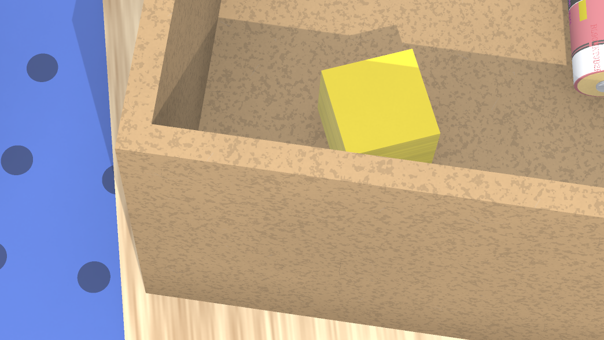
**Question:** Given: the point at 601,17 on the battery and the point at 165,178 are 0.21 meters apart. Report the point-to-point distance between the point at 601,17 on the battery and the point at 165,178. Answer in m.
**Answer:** 0.21 meters

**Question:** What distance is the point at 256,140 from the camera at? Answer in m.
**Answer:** 0.453 meters

